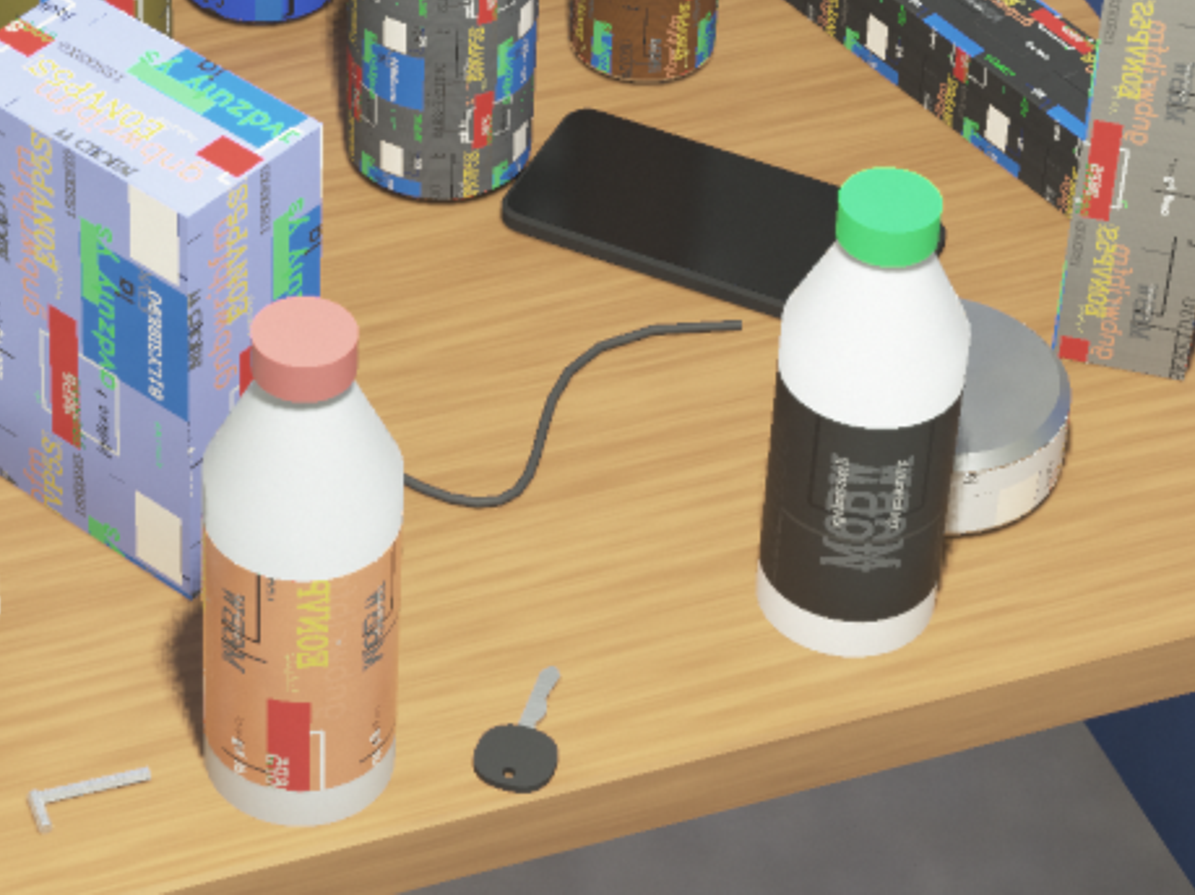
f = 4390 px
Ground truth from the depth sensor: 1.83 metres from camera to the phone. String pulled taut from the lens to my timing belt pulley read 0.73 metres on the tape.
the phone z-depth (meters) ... 1.83
